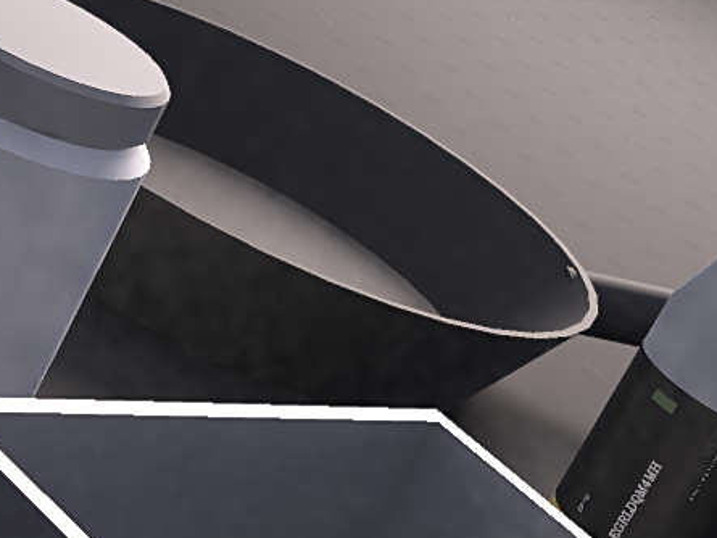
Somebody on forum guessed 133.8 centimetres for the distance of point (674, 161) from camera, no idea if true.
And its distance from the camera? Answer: 136.1 centimetres
